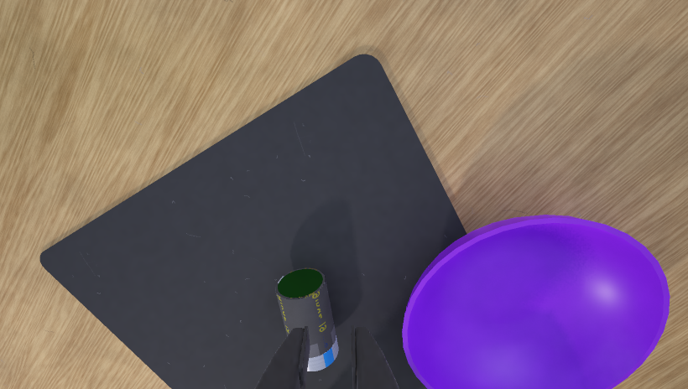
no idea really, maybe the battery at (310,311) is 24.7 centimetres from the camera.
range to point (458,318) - 23.9 centimetres
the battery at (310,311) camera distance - 20.8 centimetres
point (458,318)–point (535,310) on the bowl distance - 5.3 centimetres
